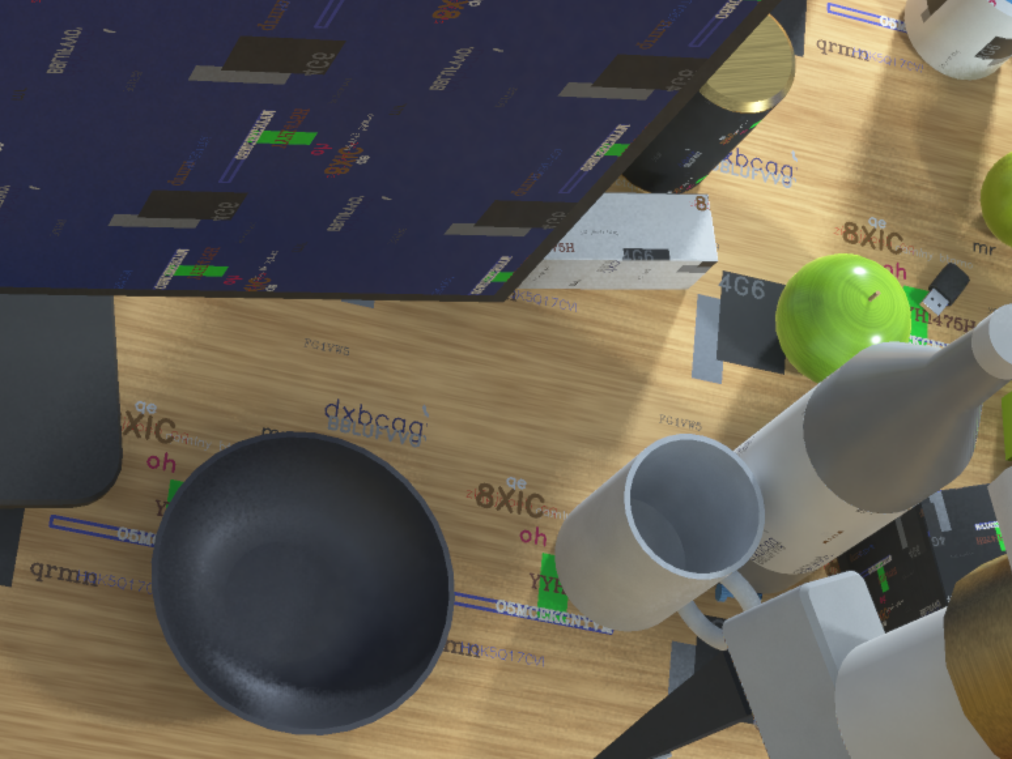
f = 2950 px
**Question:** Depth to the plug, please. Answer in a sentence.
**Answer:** Relative to the camera, the plug sits at a depth of 5.5 ft.

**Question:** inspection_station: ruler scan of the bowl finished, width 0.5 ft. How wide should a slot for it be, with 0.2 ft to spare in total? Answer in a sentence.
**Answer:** It works out to 0.7 ft.

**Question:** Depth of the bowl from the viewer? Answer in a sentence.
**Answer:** The bowl has a depth from the camera of 4.9 ft.

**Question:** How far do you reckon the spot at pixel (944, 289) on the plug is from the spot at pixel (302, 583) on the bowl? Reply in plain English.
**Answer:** Straight-line distance, the spot at pixel (944, 289) on the plug to the spot at pixel (302, 583) on the bowl: 1.4 ft.

